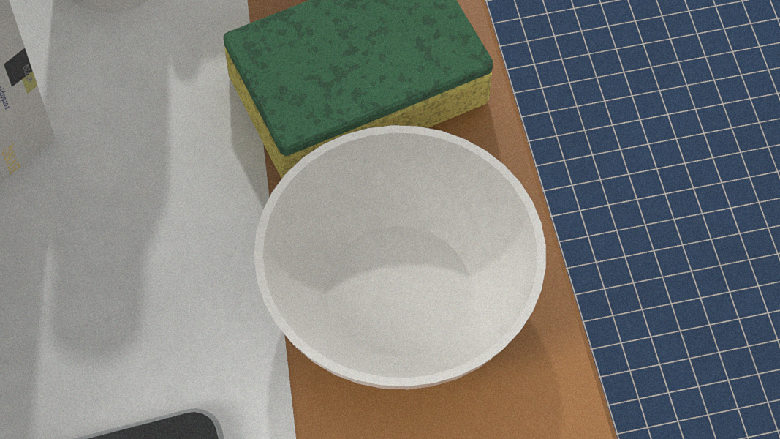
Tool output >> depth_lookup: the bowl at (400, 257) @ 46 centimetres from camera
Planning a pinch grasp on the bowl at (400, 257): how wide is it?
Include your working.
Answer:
Depth = 46.0 cm, as given
Edges: (302, 158), (497, 353)
Size in the image = sqrt((497 - 302)**2 + (353 - 158)**2) = 276 px
Focal length ~ 1650 px
Actual size = depth * size in the image / focal length = 46.0 * 276 / 1650 = 7.7 cm
